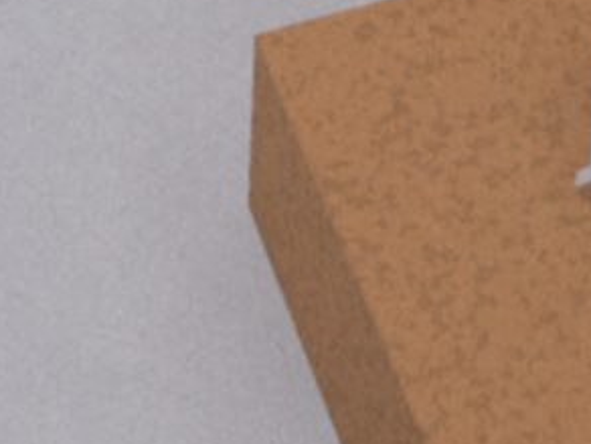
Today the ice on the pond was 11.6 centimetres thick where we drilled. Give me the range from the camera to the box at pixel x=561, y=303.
23.7 centimetres
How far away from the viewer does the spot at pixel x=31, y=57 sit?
35.9 centimetres
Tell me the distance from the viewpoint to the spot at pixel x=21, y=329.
32.1 centimetres
